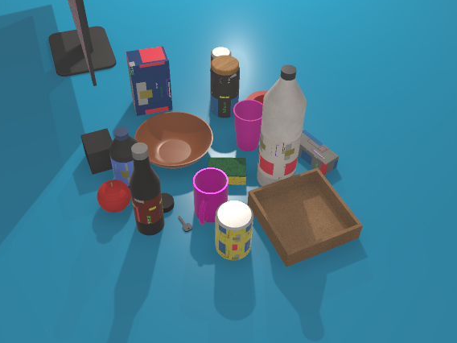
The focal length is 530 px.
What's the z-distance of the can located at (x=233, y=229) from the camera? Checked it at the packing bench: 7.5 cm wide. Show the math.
Actual size = 7.5 cm (from the question)
Endpoints: (216, 230), (252, 230)
Size in pixels = 252 - 216 = 36 px
Distance = focal length * actual size / size in pixels = 530 * 7.5 / 36 = 110.4 cm
